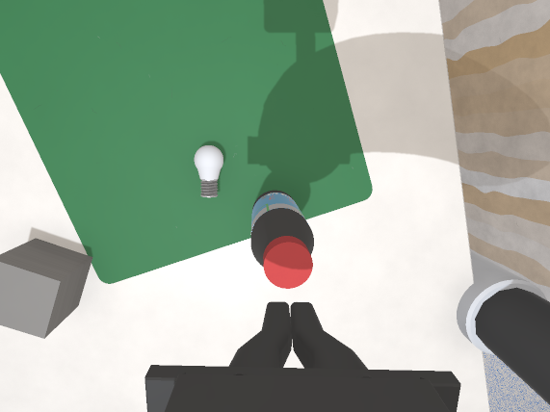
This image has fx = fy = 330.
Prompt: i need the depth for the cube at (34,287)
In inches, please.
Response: Approx. 11.2 inches.

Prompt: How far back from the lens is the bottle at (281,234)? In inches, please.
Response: Approx. 8.6 inches.

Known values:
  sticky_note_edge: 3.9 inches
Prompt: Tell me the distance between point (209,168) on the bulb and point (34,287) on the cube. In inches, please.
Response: Approx. 7.3 inches.

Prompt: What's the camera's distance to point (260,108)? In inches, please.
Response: Approx. 12.7 inches.

